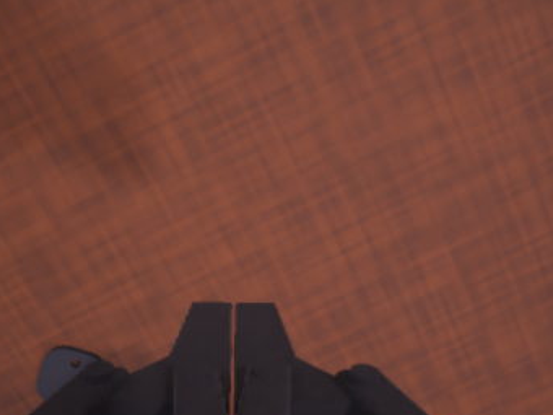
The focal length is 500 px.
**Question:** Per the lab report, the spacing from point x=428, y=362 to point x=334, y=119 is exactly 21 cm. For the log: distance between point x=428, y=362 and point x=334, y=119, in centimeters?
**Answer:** 21

